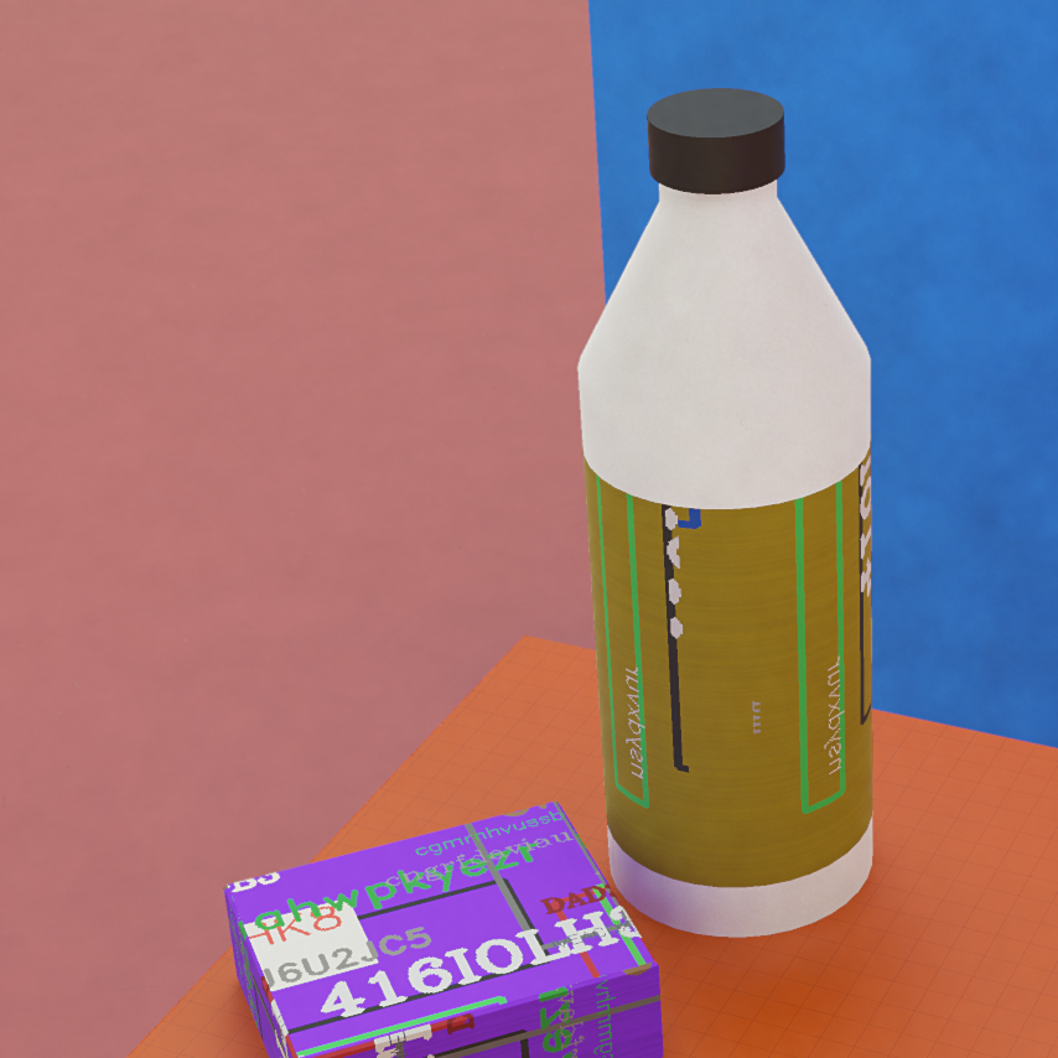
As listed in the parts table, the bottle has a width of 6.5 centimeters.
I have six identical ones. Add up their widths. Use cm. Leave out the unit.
39
